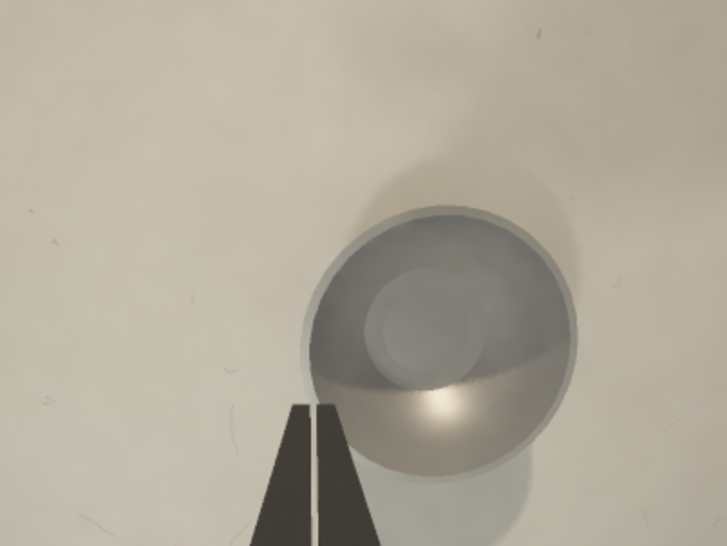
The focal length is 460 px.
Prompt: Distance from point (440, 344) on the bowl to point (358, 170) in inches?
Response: 3 inches

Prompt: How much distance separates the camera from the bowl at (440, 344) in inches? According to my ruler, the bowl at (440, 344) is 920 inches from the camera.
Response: Roughly 7.1 inches. The 920 inches figure must have the wrong number or unit.

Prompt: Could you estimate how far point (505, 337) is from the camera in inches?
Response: 6.9 inches

